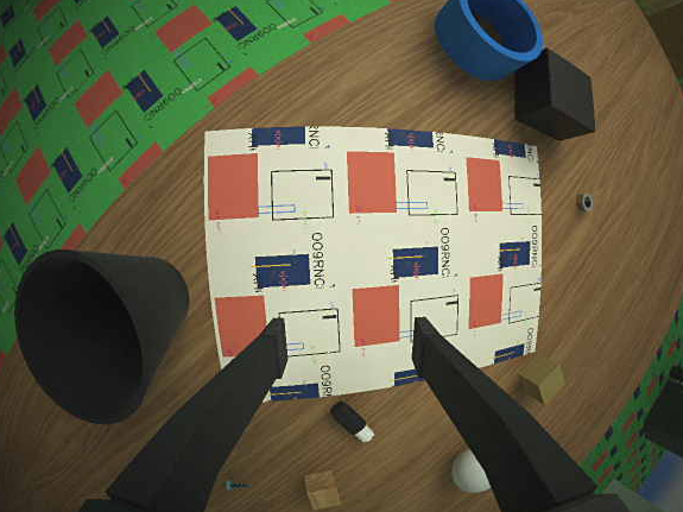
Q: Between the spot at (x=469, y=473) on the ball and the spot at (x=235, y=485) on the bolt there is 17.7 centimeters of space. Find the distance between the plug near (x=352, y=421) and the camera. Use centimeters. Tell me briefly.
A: The camera is 18.9 cm from the plug near (x=352, y=421).
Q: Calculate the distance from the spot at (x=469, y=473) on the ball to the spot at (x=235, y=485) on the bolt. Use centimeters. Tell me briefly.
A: 17.7 cm
